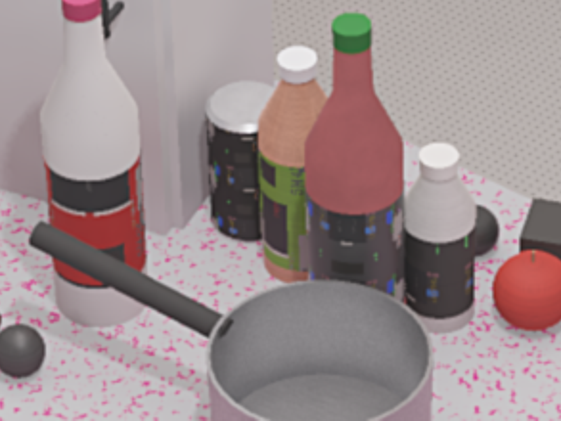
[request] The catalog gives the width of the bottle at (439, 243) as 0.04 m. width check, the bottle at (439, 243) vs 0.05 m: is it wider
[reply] No
